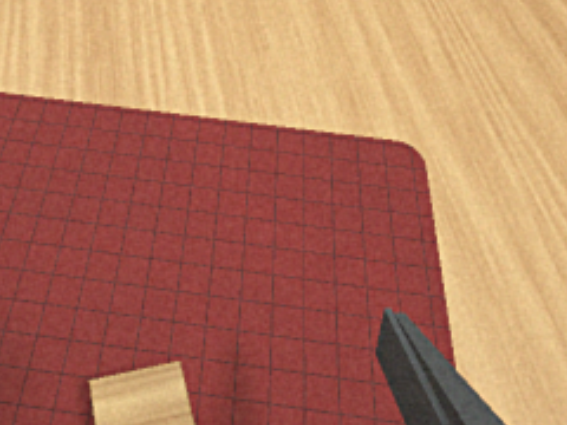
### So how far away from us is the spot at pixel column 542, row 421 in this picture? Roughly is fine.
approximately 0.27 metres

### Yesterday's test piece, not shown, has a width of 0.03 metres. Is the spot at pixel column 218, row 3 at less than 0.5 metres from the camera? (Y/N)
Y

